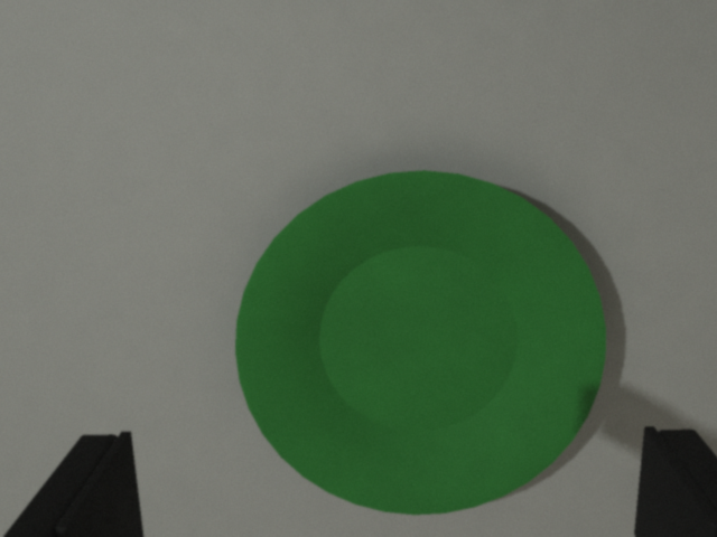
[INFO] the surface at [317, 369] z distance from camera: 304mm
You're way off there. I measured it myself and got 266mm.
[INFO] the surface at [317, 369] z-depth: 266mm
